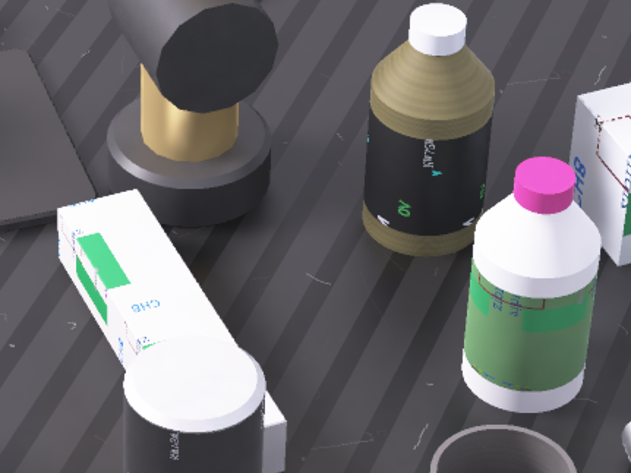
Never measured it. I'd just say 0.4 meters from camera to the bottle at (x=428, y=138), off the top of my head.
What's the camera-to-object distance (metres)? around 1.5 meters
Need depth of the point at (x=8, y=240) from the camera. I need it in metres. around 1.6 meters
